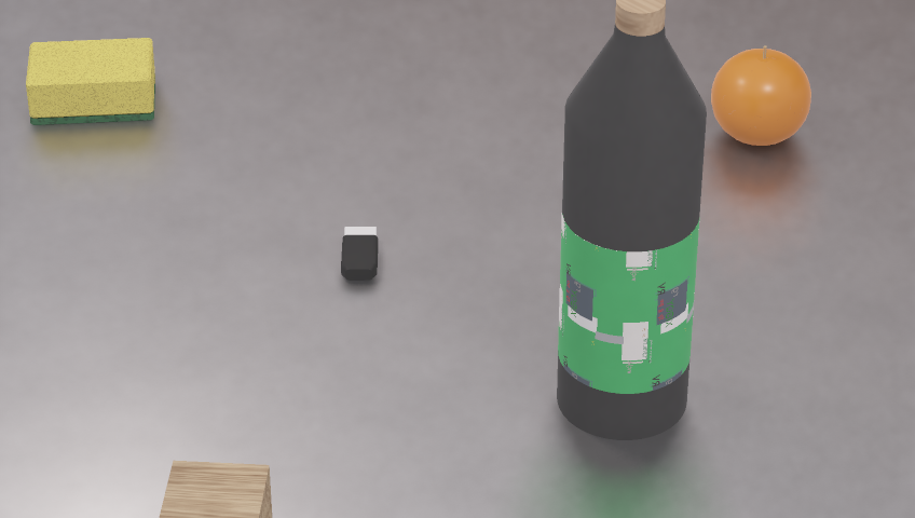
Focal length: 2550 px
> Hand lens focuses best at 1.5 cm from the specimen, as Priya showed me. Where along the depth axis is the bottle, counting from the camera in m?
1.59 m
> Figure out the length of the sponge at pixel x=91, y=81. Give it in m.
0.1 m
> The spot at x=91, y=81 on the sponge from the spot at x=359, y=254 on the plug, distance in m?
0.29 m
